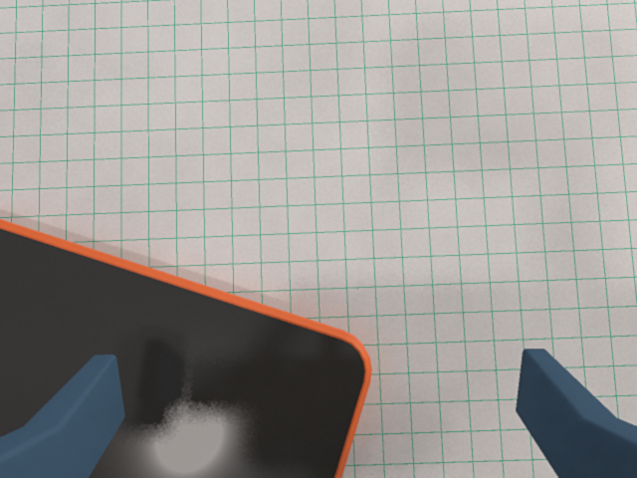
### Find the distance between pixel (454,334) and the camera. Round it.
It's 5 inches away.

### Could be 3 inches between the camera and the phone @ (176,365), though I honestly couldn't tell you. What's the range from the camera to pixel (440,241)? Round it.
Close to 5 inches.

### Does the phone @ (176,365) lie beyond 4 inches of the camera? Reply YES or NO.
YES

